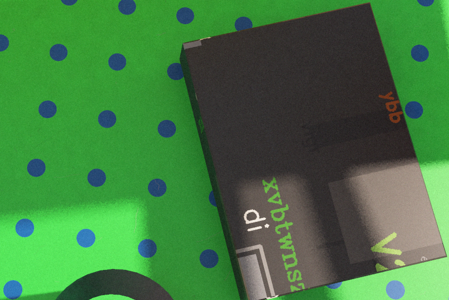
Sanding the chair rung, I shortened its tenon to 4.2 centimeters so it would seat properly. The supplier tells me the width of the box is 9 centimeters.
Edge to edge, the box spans 9 centimeters.
